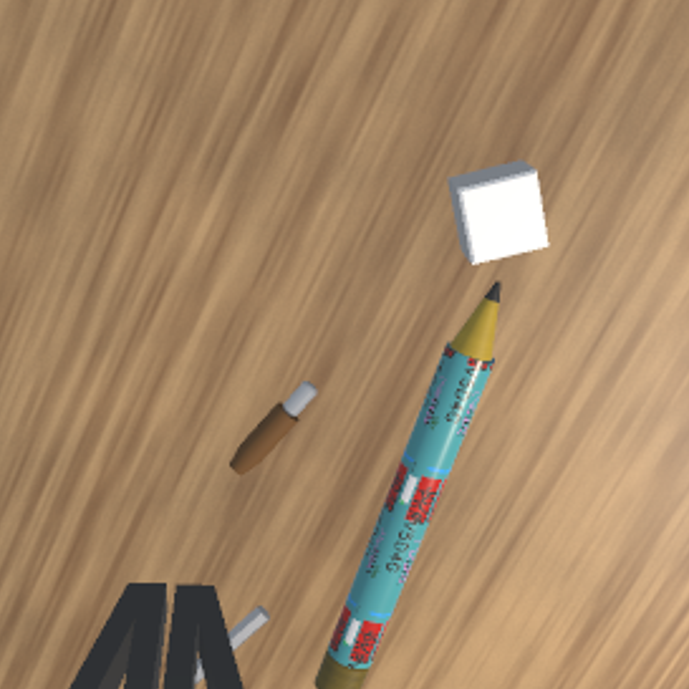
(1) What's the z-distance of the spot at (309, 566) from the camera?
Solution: approx. 37.1cm
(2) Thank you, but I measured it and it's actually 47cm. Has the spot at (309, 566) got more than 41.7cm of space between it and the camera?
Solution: yes
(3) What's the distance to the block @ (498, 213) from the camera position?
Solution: approx. 40.5cm
